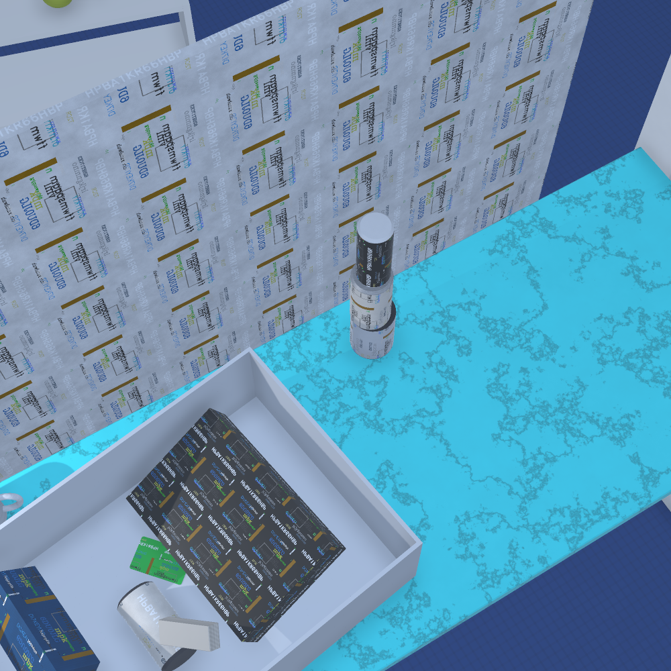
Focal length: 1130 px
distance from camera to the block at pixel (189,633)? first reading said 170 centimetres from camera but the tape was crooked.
158 centimetres.

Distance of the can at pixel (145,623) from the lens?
165 centimetres.

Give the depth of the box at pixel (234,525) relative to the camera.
167 centimetres.

